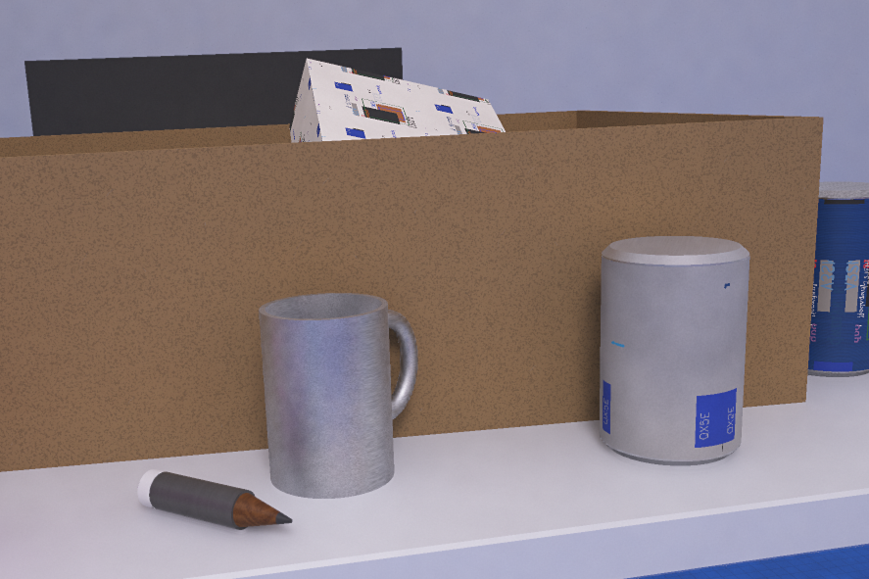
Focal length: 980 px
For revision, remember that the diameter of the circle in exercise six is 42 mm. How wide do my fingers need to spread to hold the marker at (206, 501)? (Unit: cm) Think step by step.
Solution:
Distance ≈ 45.6 cm
Edges: (210, 522), (220, 484)
Size in pixels = sqrt((220 - 210)^2 + (522 - 484)^2) = 39 px
Real size = distance * size in pixels / focal length = 45.6 * 39 / 980 = 1.8 cm
